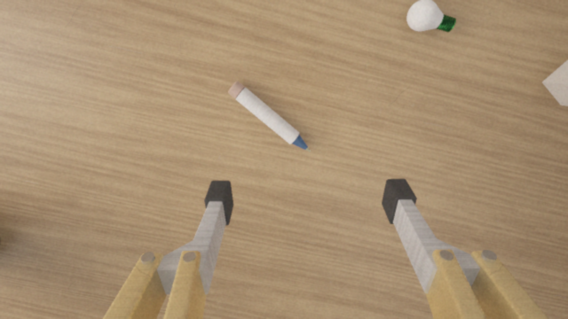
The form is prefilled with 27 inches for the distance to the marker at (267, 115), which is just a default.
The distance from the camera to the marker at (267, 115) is 10.6 inches.
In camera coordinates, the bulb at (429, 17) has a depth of 9.2 inches.
